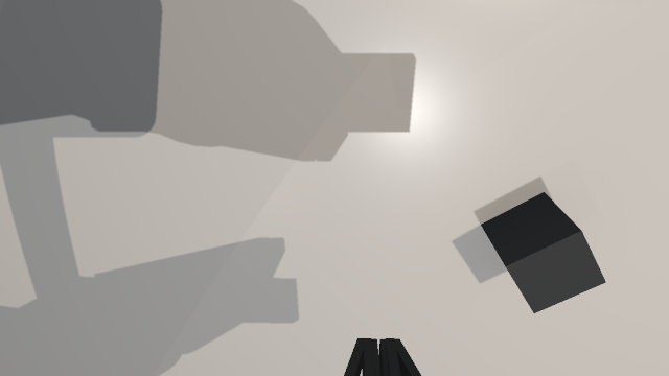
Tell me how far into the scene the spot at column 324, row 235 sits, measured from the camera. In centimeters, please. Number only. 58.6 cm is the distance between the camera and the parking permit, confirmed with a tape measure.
17.1
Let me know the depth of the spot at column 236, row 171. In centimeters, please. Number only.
15.7
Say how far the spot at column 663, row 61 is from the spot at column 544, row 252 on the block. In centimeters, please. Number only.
7.7
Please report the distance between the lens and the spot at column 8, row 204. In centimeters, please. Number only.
16.4
